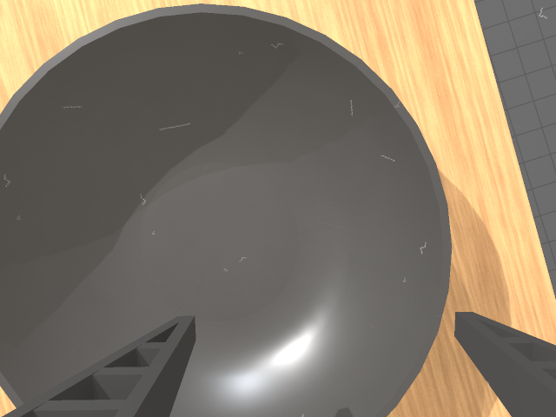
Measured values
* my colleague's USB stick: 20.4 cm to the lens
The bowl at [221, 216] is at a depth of 20.8 cm.
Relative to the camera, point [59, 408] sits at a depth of 7.7 cm.
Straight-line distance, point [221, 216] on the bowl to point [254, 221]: 1.4 cm.
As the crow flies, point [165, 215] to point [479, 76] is 14.9 cm.
